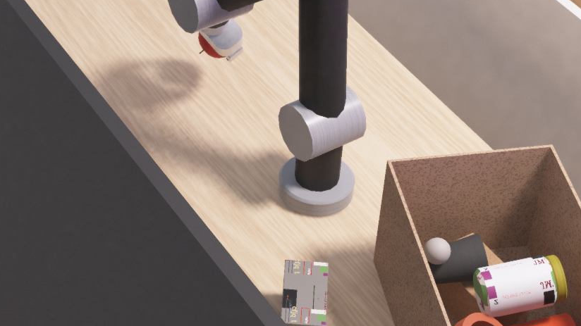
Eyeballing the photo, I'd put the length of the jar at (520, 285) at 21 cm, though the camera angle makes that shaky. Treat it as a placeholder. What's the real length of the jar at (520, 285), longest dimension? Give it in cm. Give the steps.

Depth ≈ 209.1 cm
Edge pixels: (475, 295), (564, 276)
Size in the image = √((564 − 475)² + (295 − 276)²) = 91 px
Focal length ≈ 1450 px
Physical size = depth × size in the image ÷ focal length = 209.1 × 91 ÷ 1450 = 13.1 cm
